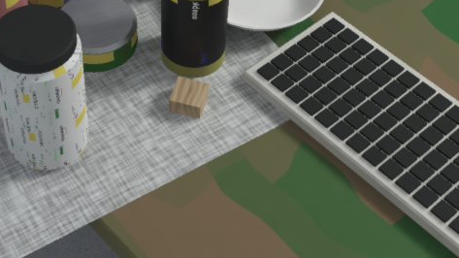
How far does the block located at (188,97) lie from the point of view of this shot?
0.875 metres
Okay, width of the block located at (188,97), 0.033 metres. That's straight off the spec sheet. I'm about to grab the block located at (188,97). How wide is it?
0.033 metres
